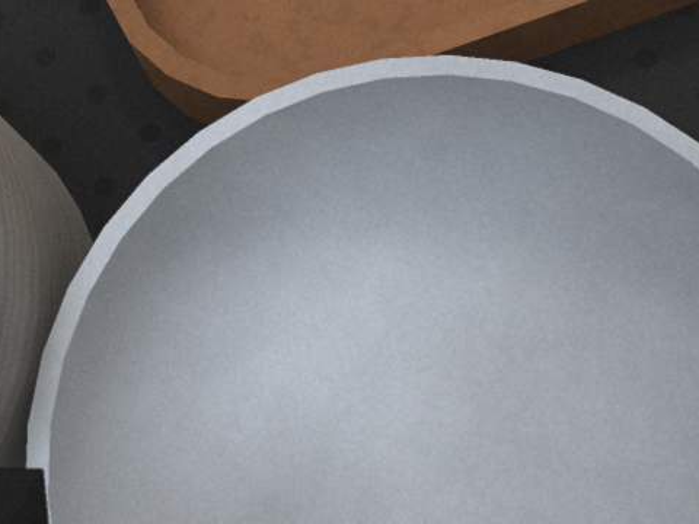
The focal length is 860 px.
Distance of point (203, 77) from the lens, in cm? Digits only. 14
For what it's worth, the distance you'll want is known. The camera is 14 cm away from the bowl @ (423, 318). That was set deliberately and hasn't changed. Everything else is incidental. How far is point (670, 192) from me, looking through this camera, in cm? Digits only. 12
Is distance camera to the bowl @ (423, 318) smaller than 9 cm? no
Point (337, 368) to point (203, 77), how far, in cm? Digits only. 5
